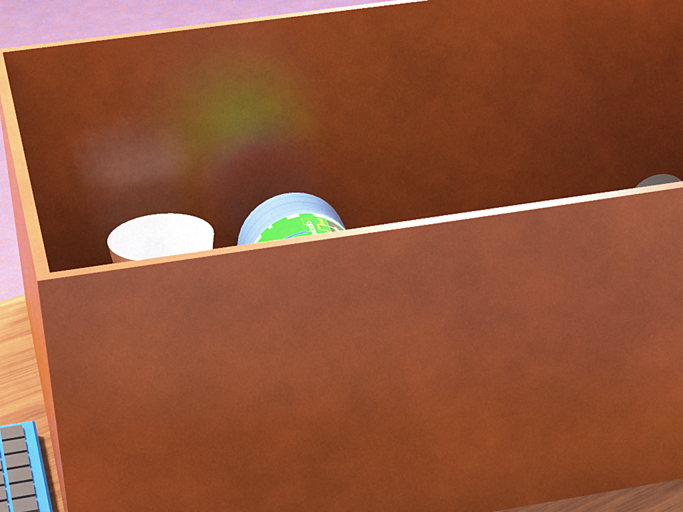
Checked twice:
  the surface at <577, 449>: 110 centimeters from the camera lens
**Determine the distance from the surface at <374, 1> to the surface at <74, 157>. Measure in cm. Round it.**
276 centimeters

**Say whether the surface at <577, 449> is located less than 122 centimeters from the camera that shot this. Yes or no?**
Yes

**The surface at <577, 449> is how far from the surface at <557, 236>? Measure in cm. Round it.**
14 centimeters

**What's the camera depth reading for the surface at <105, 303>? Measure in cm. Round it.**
99 centimeters

